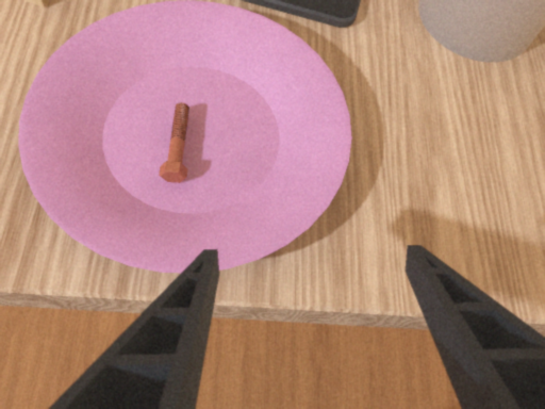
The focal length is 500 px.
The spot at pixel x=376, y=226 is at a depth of 0.268 m.
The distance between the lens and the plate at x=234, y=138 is 0.279 m.
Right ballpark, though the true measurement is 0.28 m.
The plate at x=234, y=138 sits 0.28 m from the camera.
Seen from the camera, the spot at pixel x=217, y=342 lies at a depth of 1.006 m.
